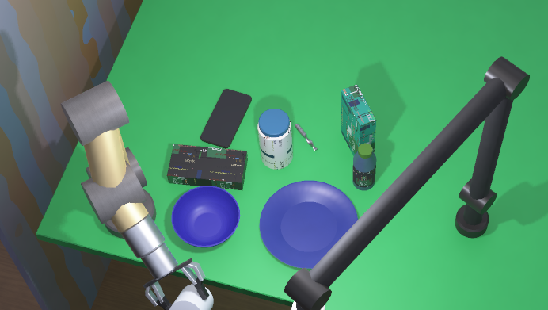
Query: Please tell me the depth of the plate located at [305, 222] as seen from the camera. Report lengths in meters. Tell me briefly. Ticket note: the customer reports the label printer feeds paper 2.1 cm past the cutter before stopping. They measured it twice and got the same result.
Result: 2.35 m or so.
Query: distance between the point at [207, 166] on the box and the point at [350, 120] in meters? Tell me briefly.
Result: Roughly 0.33 m in a straight line.
